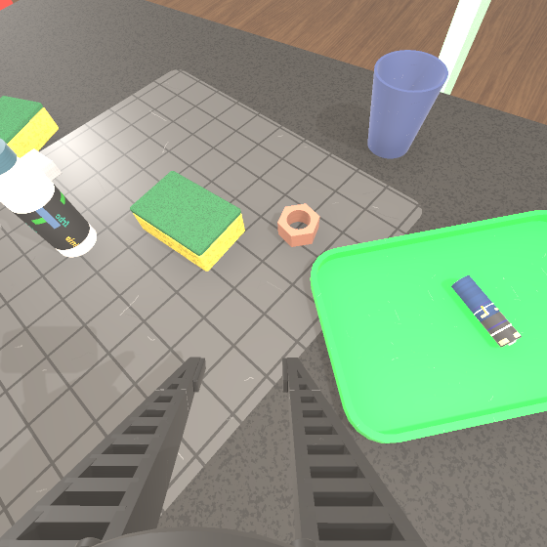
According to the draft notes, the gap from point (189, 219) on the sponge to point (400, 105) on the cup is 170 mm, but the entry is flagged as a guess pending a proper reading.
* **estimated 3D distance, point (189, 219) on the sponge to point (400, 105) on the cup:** 242 mm.
